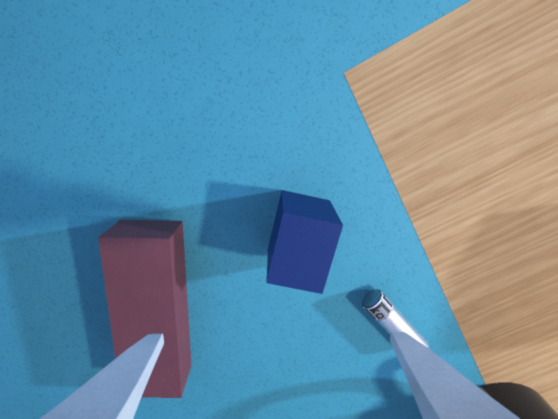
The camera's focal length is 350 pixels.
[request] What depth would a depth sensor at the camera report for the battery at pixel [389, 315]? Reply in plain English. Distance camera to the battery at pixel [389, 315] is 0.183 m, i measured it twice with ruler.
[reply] That's 0.183 m.
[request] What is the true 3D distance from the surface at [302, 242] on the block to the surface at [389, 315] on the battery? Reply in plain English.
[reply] 0.075 m
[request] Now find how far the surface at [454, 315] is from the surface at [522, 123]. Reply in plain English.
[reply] I get 0.107 m.
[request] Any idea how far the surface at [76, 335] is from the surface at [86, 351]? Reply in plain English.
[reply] Straight line: 0.012 m.
